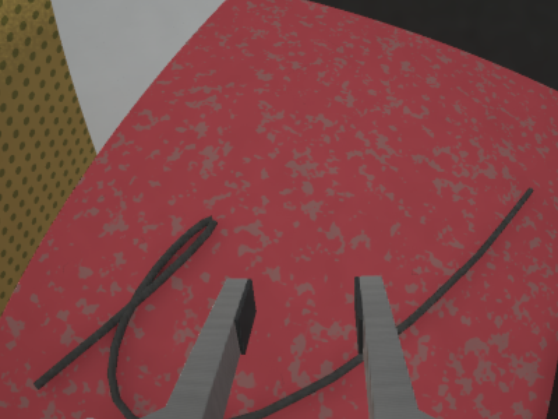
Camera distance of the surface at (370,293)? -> 107 millimeters
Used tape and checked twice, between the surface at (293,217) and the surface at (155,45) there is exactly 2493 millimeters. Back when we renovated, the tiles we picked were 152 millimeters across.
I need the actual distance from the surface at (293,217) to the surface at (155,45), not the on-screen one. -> 2493 millimeters
